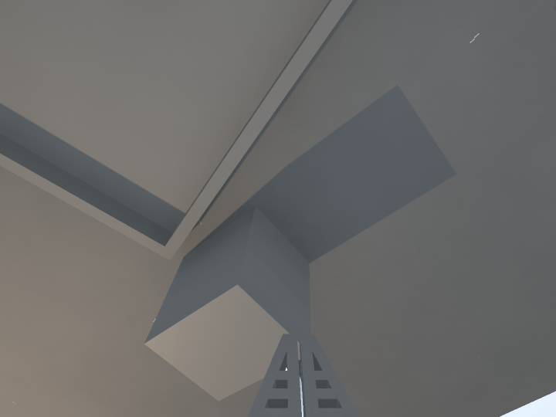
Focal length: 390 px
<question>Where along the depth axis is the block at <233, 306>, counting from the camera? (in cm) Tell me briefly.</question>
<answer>It's 13.7 cm away.</answer>
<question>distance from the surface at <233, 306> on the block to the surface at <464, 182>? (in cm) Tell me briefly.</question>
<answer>Around 11.1 cm.</answer>
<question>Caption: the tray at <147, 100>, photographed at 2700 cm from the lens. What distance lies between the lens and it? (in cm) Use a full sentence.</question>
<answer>It looks closer to 15.8 cm, so I'd double-check that 2700 cm.</answer>
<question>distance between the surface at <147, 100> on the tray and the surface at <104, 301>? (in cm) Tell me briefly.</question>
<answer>About 11.9 cm, straight-line.</answer>
